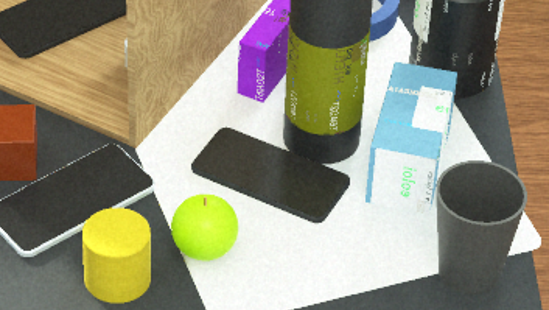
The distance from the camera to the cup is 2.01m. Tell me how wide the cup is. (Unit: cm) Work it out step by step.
Distance from the camera = 201.0 cm (your figure)
Endpoints: (437, 227), (517, 227)
Span in pixels = 517 - 437 = 80 px
Focal length ≈ 1890 px
Actual span = distance from the camera · span in pixels / focal length = 201.0 · 80 / 1890 = 8.5 cm
